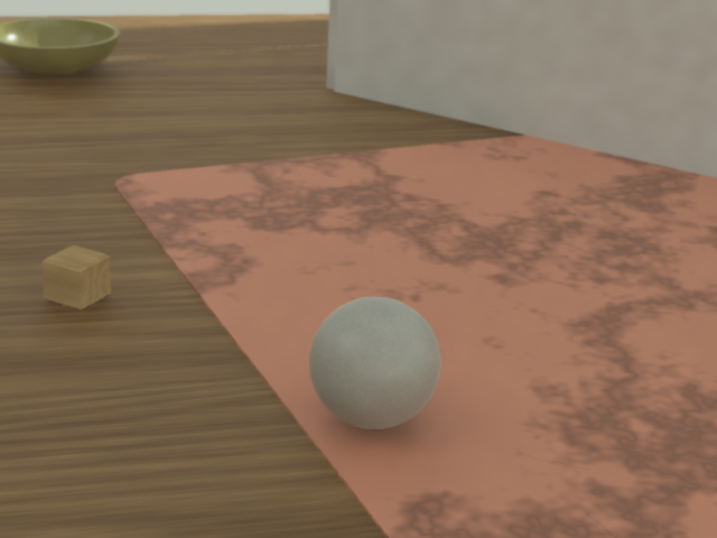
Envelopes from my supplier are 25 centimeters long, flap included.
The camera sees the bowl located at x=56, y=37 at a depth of 85 centimeters.
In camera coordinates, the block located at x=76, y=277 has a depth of 50 centimeters.
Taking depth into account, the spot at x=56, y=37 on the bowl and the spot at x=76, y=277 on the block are 39 centimeters apart.
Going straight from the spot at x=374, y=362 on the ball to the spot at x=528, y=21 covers 36 centimeters.
